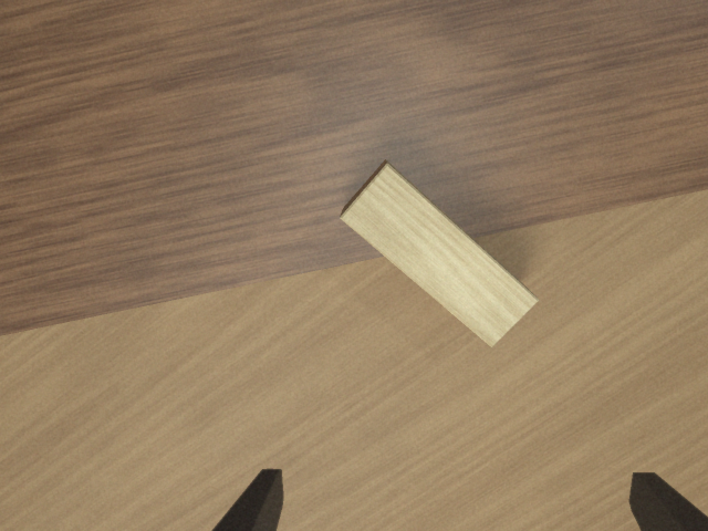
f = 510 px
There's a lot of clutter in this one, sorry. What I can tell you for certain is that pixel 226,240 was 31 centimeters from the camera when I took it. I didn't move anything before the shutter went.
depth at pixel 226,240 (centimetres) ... 31
